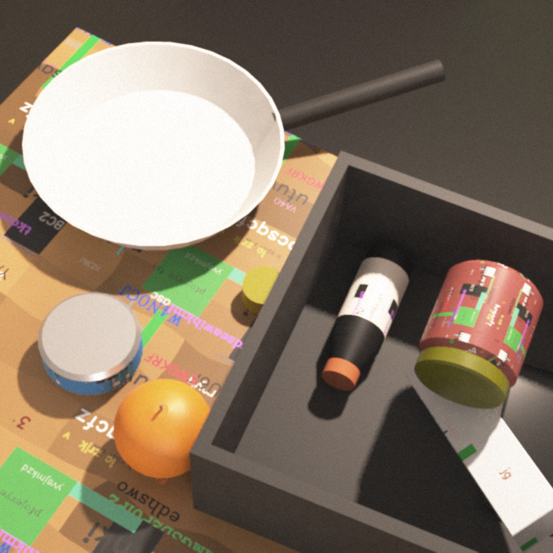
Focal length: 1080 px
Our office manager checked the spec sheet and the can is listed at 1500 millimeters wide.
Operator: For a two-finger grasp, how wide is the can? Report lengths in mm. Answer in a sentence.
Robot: About 83 millimeters, going by the photo. Is 1500 millimeters a typo?
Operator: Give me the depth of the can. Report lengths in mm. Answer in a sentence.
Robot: The depth is 902 millimeters.
